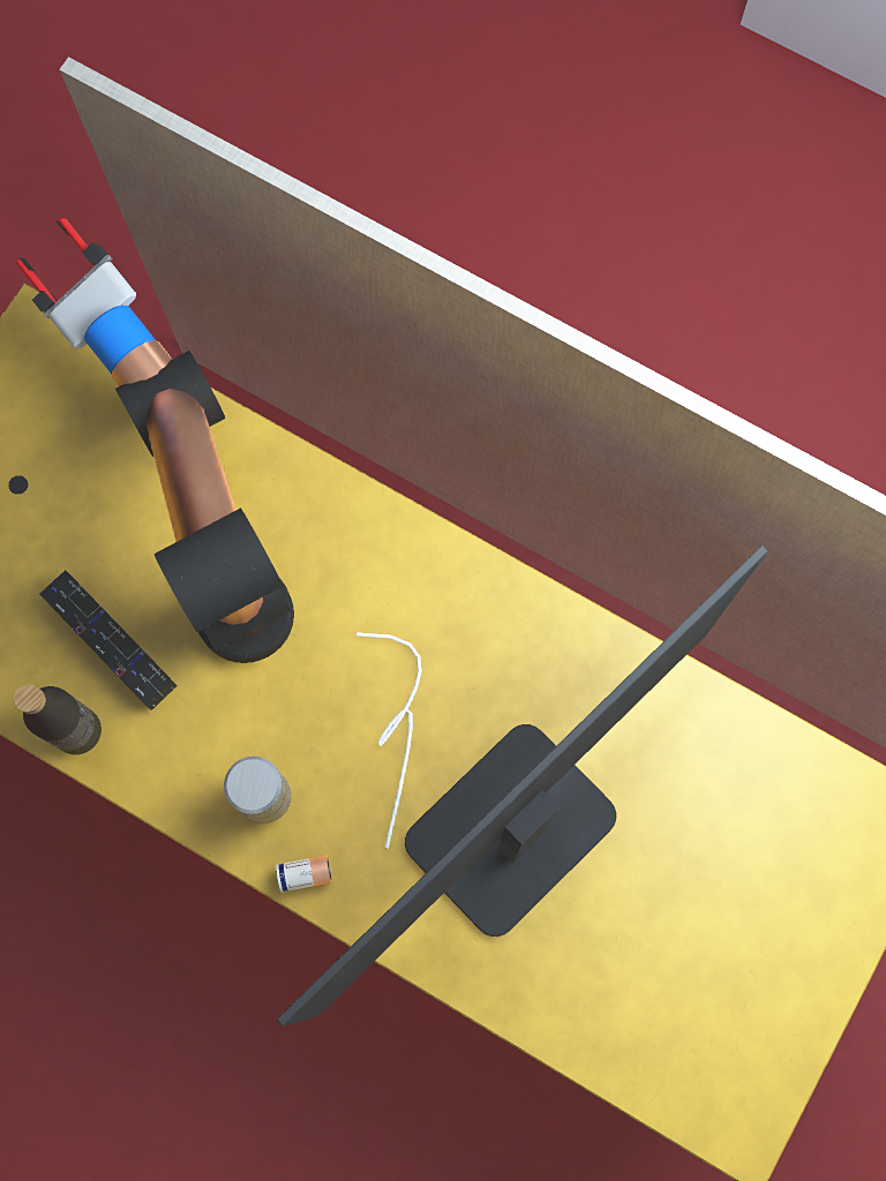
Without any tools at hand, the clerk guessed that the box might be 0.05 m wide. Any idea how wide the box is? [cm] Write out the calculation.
Depth ≈ 192.5 cm
Edges: (95, 652), (120, 627)
Span in the image = sqrt((120 - 95)^2 + (652 - 627)^2) = 35 px
Focal length ≈ 1580 px
True span = depth * span in the image / focal length = 192.5 * 35 / 1580 = 4.3 cm
